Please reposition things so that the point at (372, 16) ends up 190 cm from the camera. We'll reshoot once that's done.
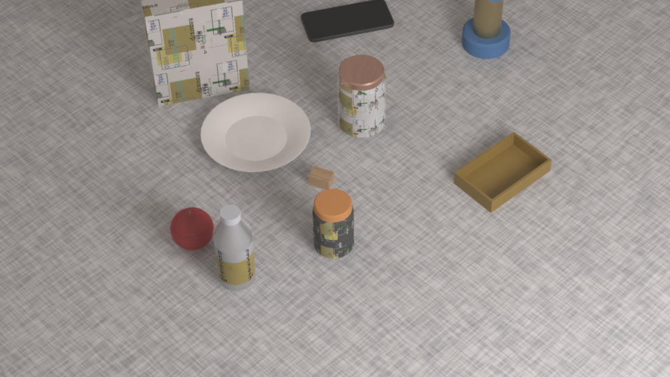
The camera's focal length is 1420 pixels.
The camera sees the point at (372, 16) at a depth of 257 cm.
